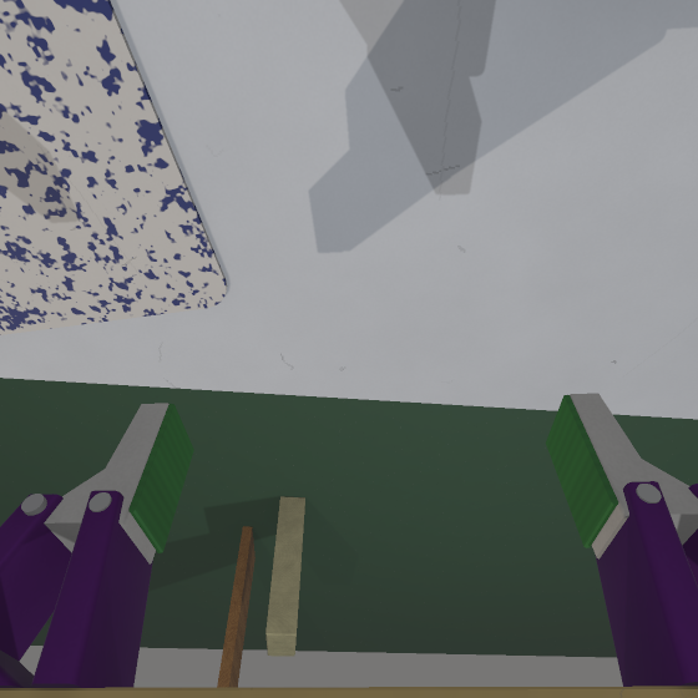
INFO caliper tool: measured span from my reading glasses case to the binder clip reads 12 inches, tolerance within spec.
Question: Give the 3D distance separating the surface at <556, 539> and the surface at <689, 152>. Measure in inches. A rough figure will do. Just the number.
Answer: 106

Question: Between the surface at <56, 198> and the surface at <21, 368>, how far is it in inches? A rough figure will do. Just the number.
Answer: 3

